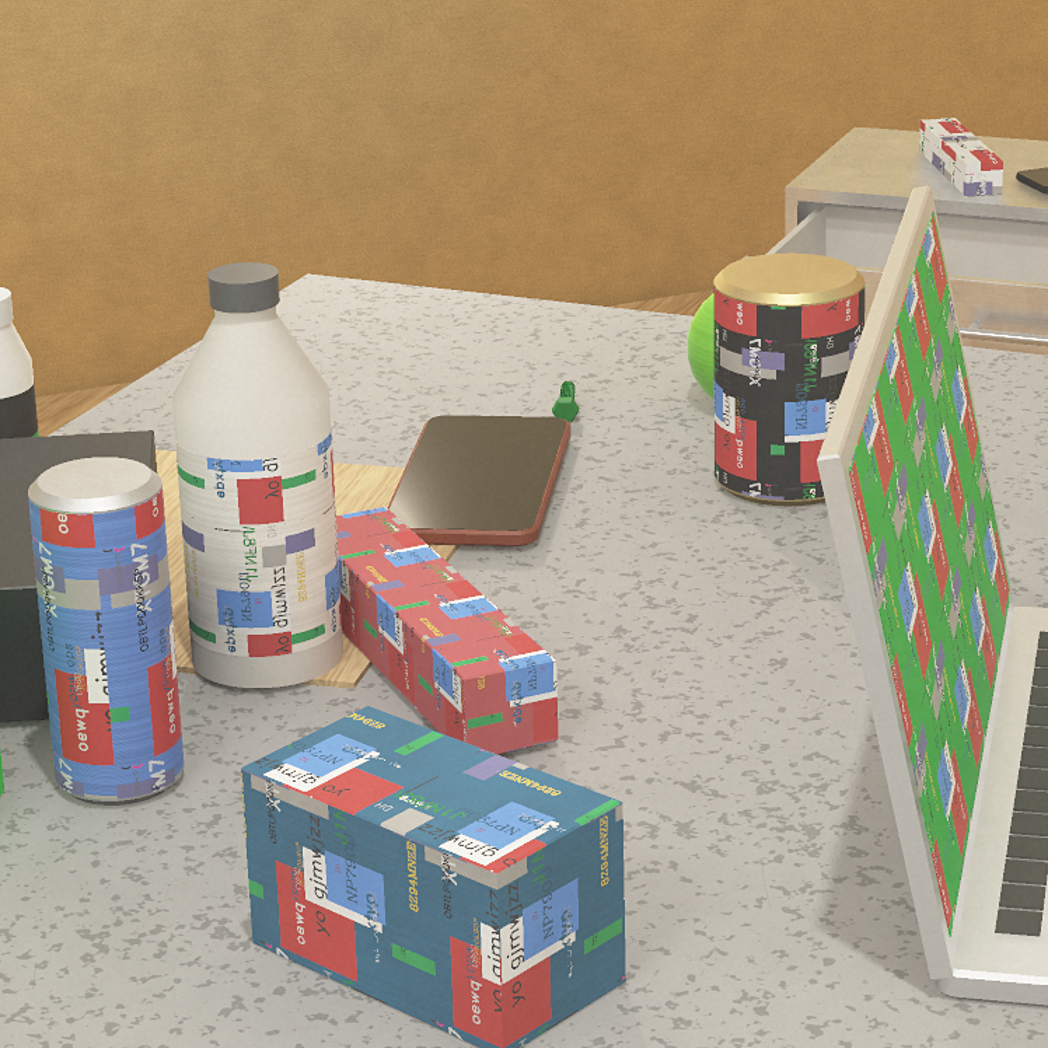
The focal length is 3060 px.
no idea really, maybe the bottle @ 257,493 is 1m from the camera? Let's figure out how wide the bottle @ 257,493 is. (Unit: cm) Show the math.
Depth ≈ 131.2 cm
Endpoints: (178, 480), (333, 469)
Apparent size = √((333 - 178)² + (480 - 469)²) = 155 px
Physical size = depth · apparent size / focal length = 131.2 · 155 / 3060 = 6.6 cm
